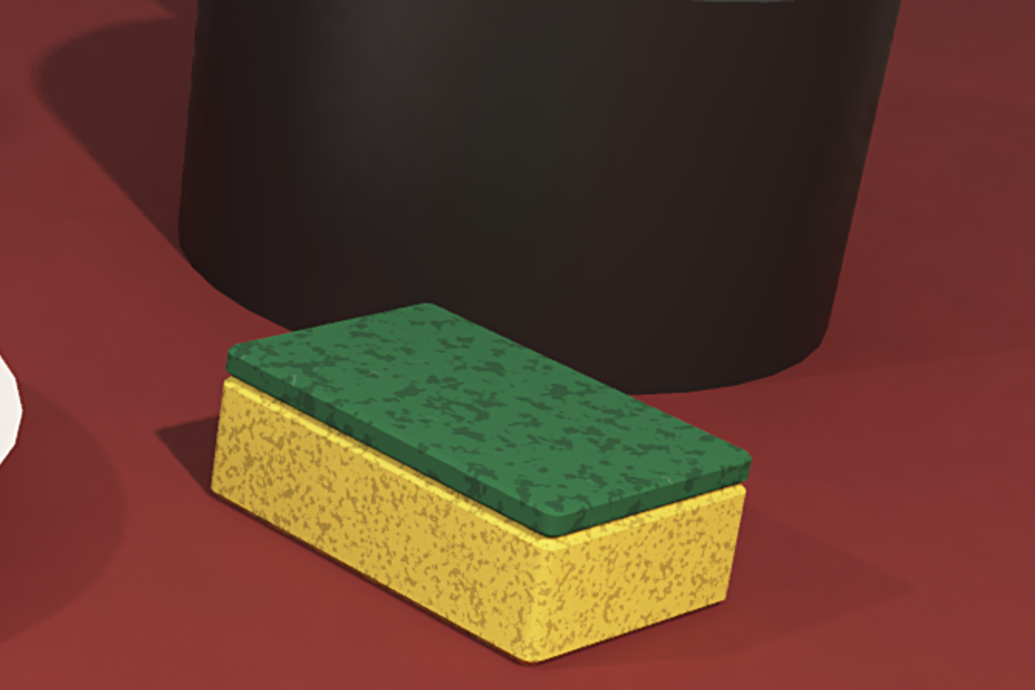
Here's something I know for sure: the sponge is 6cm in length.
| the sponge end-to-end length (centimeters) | 6 |
